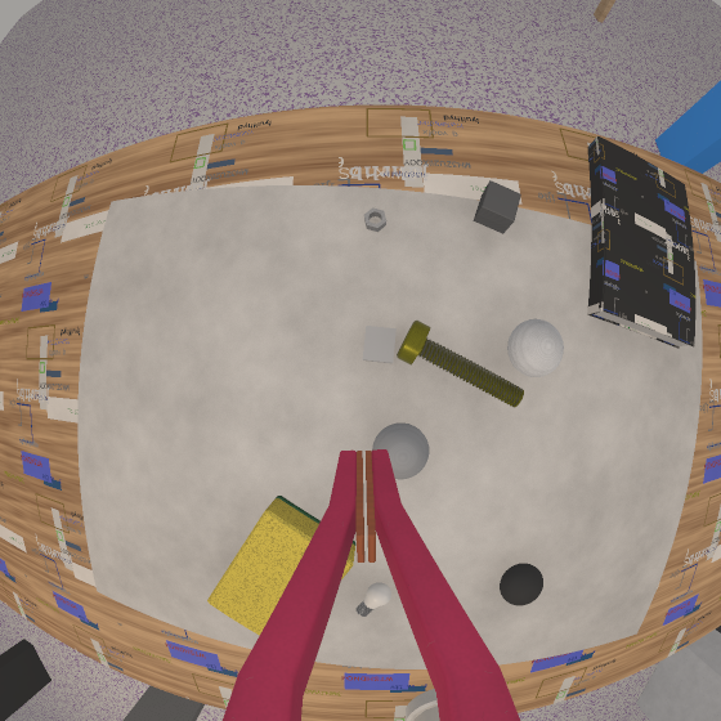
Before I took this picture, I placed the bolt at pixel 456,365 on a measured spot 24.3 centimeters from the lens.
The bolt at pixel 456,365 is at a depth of 24.3 centimeters.
